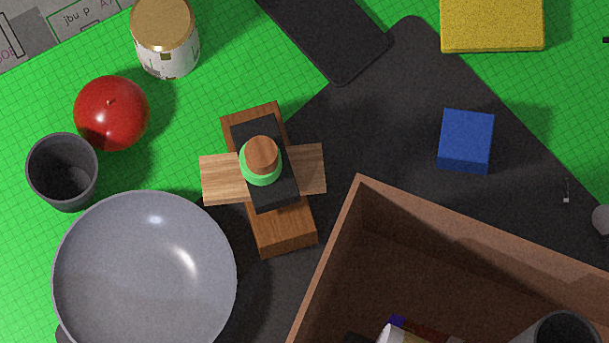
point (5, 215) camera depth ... 3.51 meters
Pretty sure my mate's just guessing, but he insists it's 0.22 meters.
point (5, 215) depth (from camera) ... 3.51 meters
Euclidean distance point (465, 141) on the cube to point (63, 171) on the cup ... 0.42 meters
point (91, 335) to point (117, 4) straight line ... 0.96 meters
